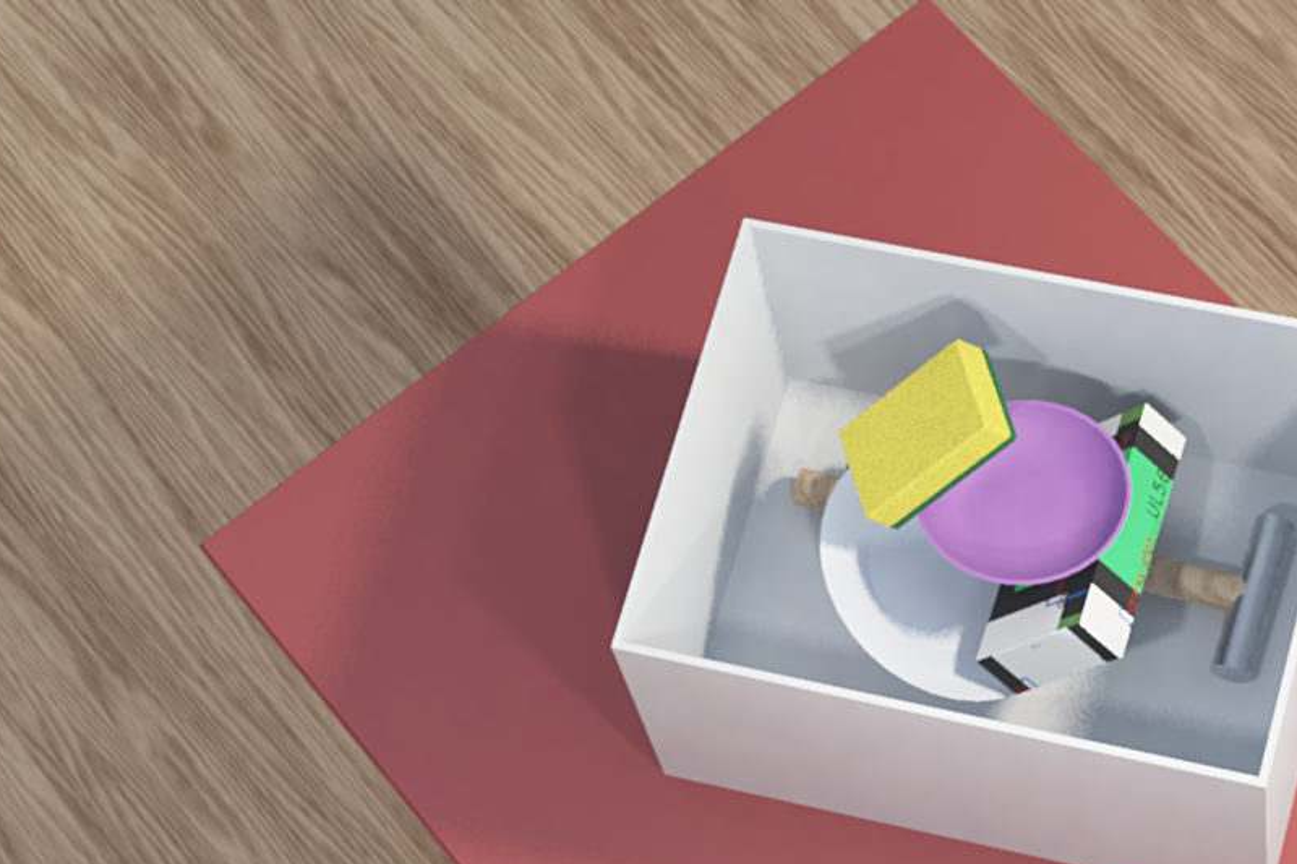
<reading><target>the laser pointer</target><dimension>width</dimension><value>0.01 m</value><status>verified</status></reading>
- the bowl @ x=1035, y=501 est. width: 0.13 m
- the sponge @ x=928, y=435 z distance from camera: 2.37 m
